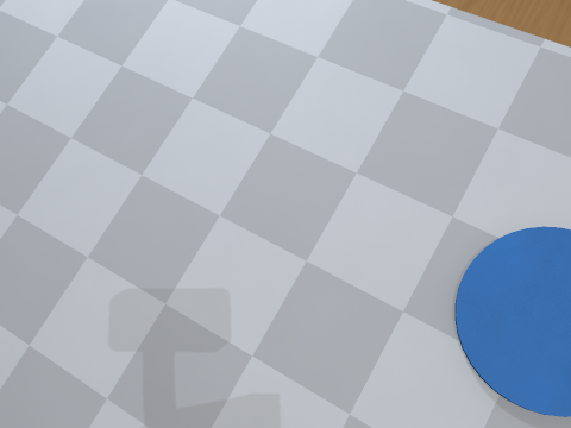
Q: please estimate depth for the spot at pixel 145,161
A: ~32.4cm
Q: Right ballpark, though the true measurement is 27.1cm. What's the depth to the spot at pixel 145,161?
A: 27.1cm
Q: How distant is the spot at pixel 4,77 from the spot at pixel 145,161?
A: ~10.6cm
